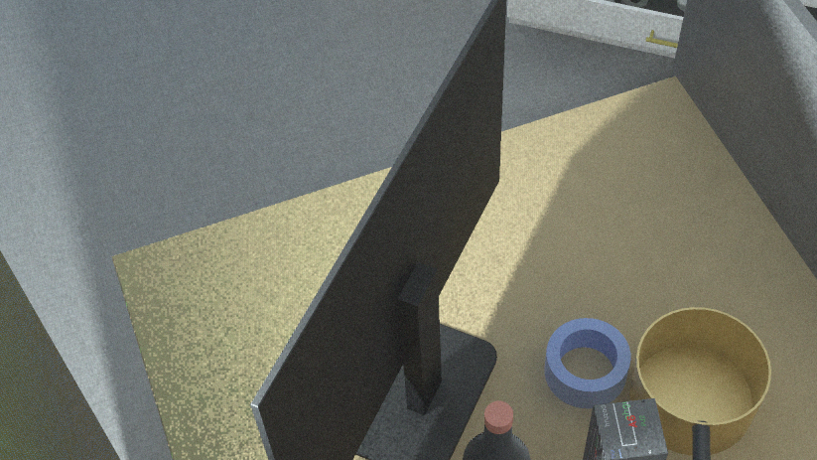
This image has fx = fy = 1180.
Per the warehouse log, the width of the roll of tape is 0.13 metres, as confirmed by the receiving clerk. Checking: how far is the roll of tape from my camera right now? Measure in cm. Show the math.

Physical span ~ 13.0 cm, as given
Endpoints: (546, 355), (627, 371)
Apparent span = sqrt((627 - 546)**2 + (371 - 355)**2) = 83 px
Distance from the camera = focal length * physical span / apparent span = 1180 * 13.0 / 83 = 184.8 cm
